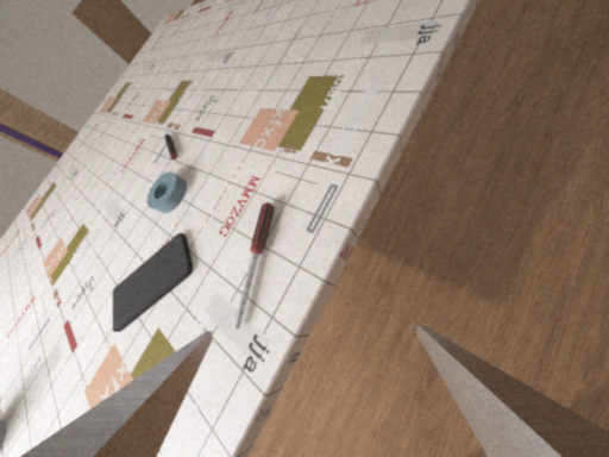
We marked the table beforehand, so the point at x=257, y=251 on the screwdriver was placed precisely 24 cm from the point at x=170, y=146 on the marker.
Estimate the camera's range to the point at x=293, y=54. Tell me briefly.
Depth: 27.8 cm.
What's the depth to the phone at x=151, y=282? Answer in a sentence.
That's 22.7 cm.
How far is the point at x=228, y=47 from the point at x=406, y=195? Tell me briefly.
Straight line: 66.8 cm.
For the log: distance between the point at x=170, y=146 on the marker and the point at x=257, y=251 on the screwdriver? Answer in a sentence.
It's 24 cm, as stated.
